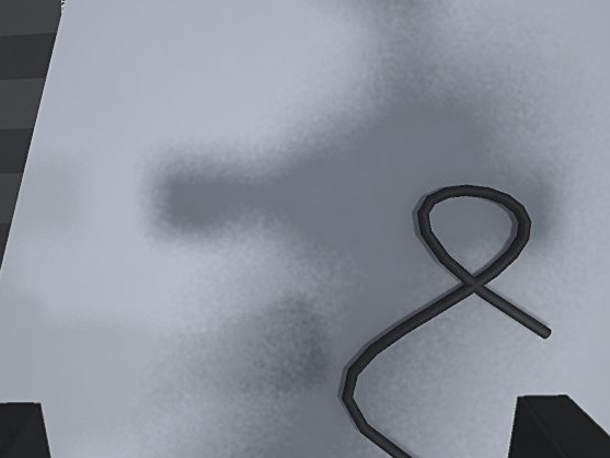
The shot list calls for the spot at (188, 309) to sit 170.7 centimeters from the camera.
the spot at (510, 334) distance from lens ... 19.8 centimeters.
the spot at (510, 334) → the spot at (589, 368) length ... 3.1 centimeters.
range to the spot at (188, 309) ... 20.7 centimeters.
